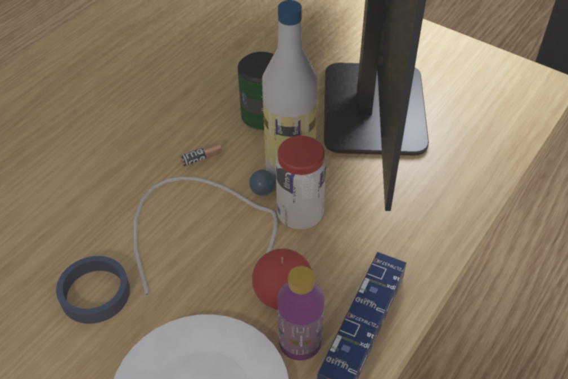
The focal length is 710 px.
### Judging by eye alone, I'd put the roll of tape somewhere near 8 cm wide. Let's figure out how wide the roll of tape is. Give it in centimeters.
9

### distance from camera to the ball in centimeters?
105

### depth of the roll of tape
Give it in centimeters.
98

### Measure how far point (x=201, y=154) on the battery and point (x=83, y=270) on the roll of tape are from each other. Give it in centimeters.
26

